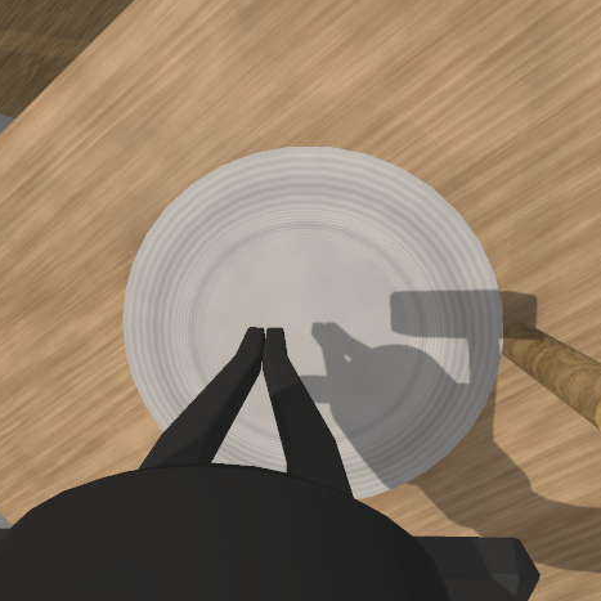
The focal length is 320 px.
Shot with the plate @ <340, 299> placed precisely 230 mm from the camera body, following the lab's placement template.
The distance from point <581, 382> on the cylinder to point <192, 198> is 241 mm.
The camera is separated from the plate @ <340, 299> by 230 mm.
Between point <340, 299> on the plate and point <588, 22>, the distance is 218 mm.
